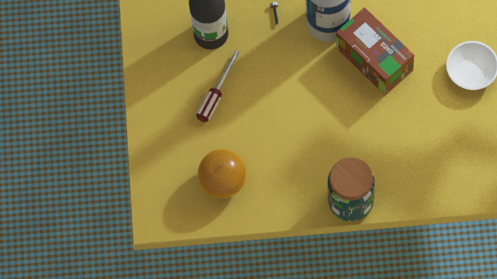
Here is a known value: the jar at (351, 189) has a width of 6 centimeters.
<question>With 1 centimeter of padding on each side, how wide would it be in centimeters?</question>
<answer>8 centimeters</answer>
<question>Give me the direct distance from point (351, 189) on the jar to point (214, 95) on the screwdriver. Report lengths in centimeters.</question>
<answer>25 centimeters</answer>
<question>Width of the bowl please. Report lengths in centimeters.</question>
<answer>7 centimeters</answer>
